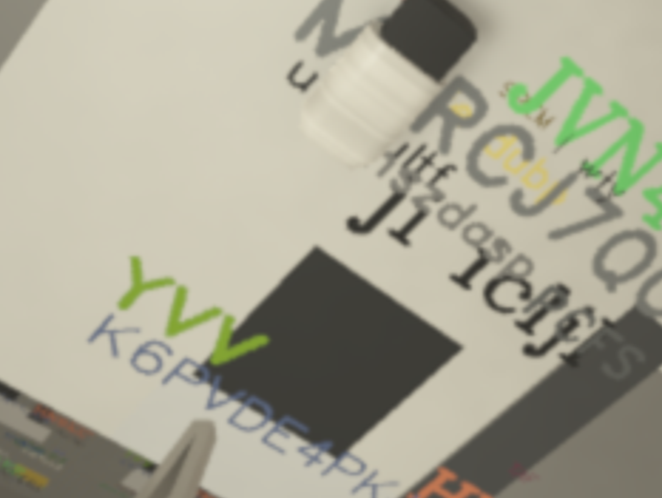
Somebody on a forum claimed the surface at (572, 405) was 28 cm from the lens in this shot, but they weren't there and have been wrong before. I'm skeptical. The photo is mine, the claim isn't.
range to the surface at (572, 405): 30.8 cm
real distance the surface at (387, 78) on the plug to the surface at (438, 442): 15.9 cm
